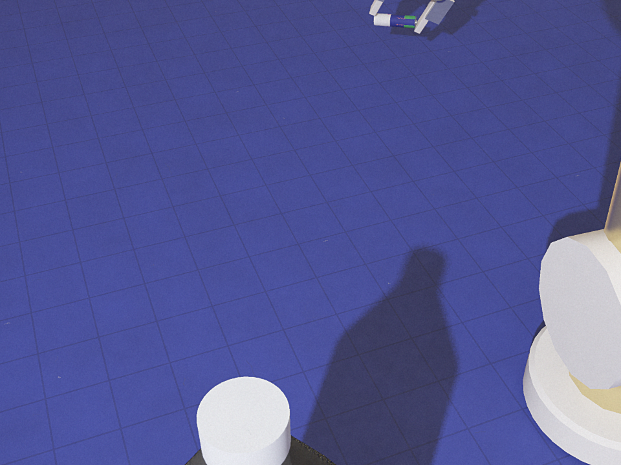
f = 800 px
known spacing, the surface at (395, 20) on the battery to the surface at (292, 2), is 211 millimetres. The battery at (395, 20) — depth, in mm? 703 millimetres
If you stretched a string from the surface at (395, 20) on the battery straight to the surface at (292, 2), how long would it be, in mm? 211 millimetres
